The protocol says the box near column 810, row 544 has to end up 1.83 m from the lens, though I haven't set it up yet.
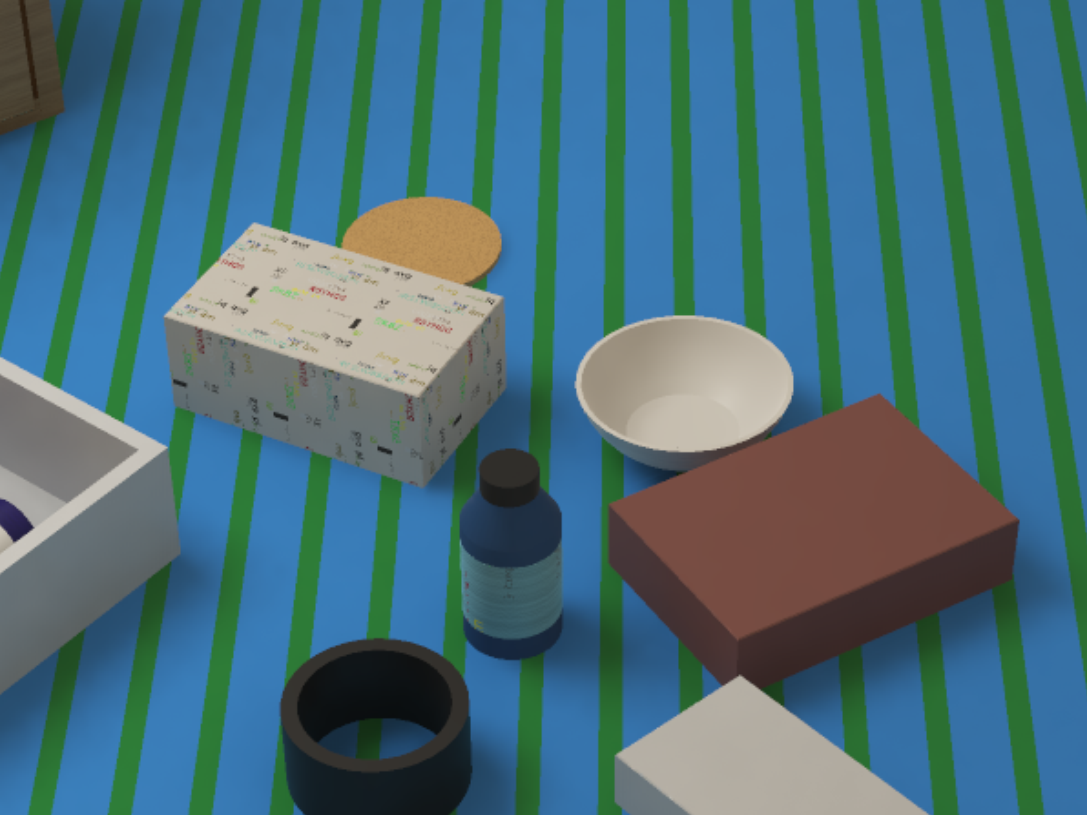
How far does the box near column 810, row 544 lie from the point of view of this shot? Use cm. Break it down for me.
Real size ≈ 18.0 cm
Edges: (652, 610), (969, 474)
Size in pixels = √((969 - 652)² + (610 - 474)²) = 345 px
Focal length ≈ 3060 px
Distance from the camera = focal length · real size / size in pixels = 3060 · 18.0 / 345 = 159.7 cm
